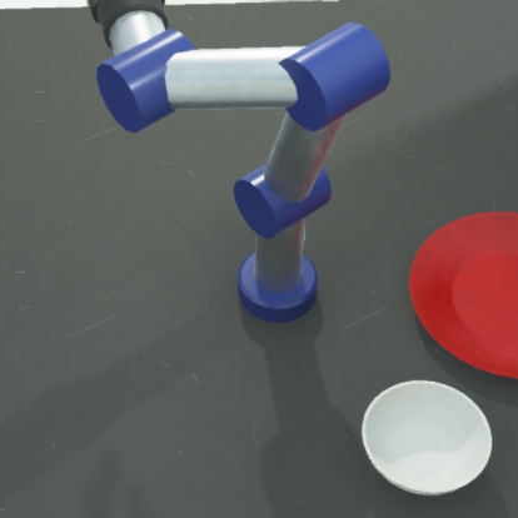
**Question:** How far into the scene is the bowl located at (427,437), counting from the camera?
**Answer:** 125 cm

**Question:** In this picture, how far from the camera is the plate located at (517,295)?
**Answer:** 137 cm

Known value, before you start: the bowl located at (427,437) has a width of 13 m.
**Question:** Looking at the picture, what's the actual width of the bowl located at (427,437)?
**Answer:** That 13 m doesn't fit this picture. I'd estimate 13 cm.

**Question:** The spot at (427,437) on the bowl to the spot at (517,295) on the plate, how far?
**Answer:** 24 cm

